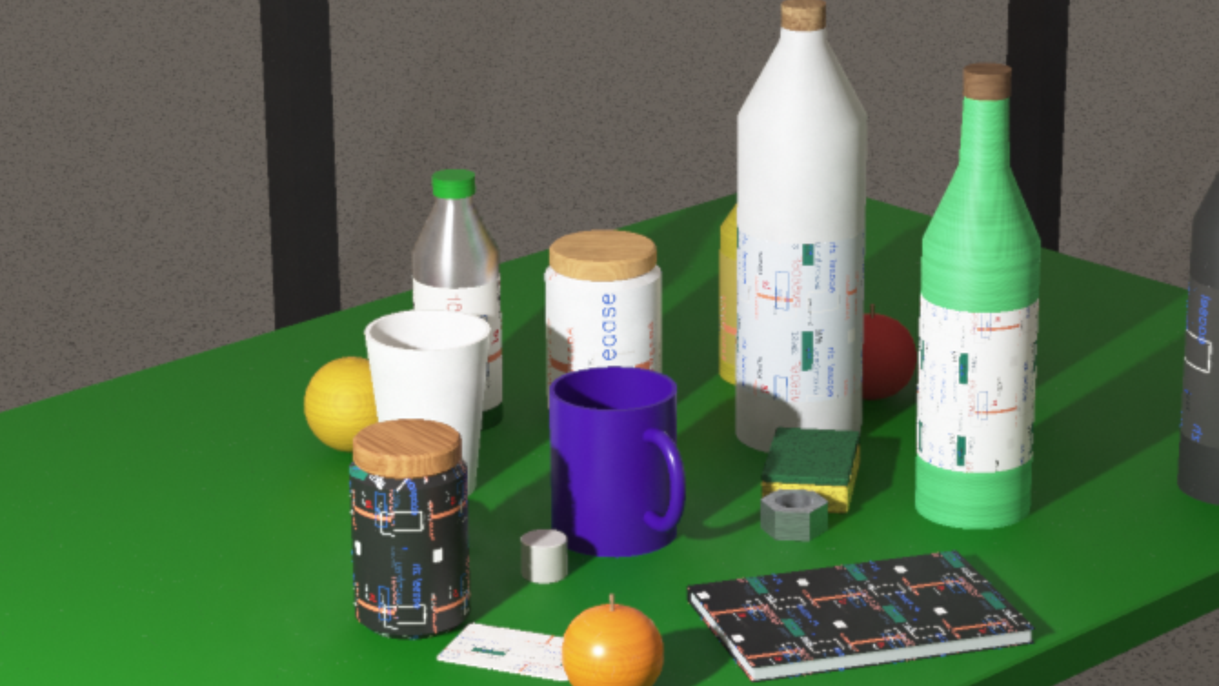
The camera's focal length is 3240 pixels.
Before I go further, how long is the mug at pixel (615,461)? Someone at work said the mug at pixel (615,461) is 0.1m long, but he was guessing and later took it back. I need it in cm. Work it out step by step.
Distance from the camera ≈ 211.7 cm
Edges: (615, 366), (619, 555)
Apparent span = √((619 - 615)² + (555 - 366)²) = 189 px
Real span = distance from the camera · apparent span / focal length = 211.7 · 189 / 3240 = 12.3 cm
